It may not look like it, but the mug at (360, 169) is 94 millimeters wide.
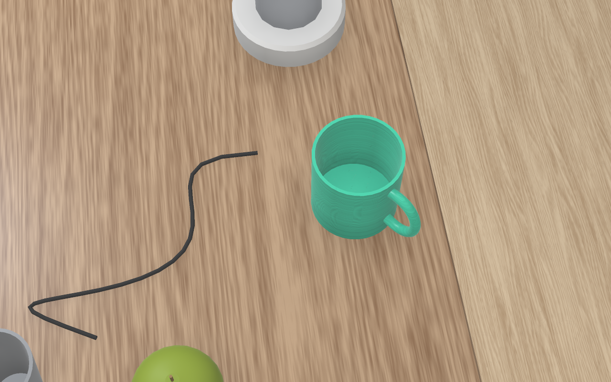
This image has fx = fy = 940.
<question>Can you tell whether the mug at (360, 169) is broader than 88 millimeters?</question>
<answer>yes</answer>
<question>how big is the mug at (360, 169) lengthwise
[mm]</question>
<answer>134 millimeters</answer>
